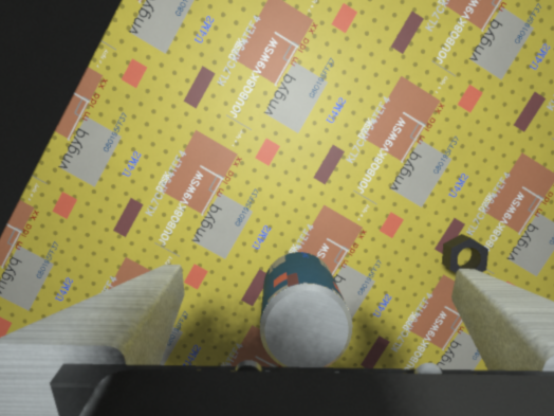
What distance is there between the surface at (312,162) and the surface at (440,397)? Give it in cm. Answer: about 34.4 cm
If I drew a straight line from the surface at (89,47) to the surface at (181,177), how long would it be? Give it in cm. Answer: about 54.4 cm
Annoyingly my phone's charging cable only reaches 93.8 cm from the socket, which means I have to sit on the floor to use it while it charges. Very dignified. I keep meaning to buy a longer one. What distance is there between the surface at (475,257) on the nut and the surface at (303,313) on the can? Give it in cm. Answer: about 21.4 cm
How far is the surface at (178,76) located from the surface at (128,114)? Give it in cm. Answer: about 6.2 cm
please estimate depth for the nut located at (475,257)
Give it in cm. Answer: about 40.4 cm
